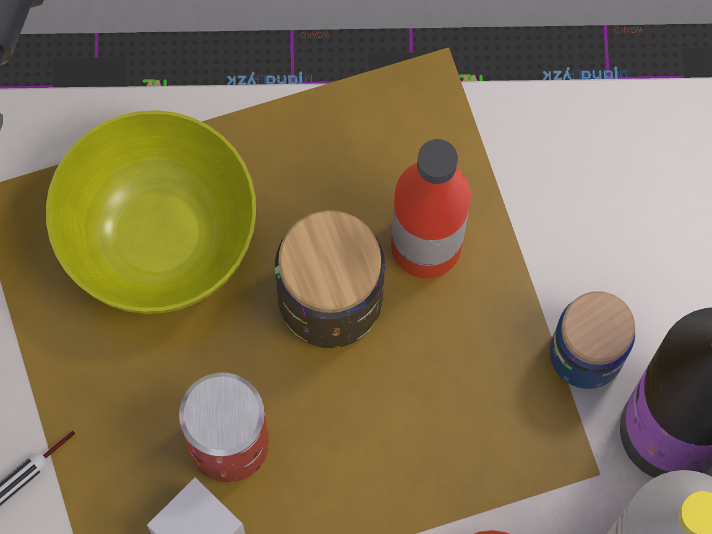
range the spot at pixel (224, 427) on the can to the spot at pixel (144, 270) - 0.2 meters
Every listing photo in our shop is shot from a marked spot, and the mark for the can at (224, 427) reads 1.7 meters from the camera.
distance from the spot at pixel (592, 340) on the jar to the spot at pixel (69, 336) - 0.4 meters
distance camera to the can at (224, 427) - 1.7 meters
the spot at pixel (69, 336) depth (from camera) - 1.8 meters
